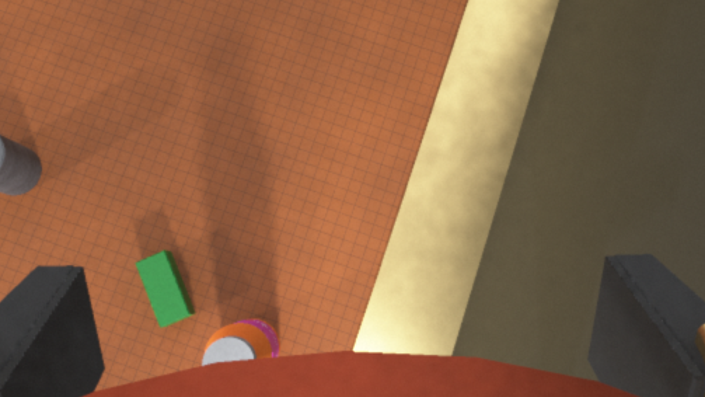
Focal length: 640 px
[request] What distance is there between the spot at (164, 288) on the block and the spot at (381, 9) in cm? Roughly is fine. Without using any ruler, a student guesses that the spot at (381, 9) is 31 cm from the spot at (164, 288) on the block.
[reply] 28 cm
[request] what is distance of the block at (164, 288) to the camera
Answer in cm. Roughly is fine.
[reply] 47 cm
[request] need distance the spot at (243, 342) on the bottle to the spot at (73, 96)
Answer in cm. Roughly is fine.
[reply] 27 cm
